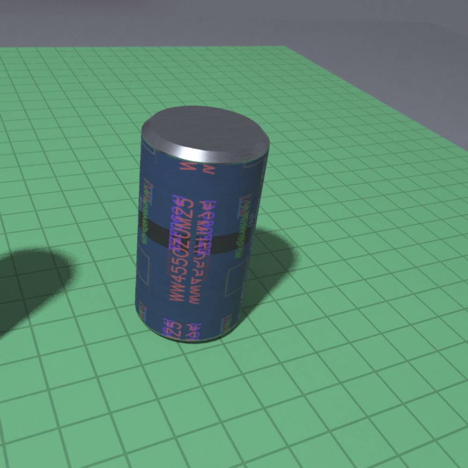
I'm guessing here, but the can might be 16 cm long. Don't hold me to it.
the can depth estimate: 27.6 cm
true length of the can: 13.2 cm
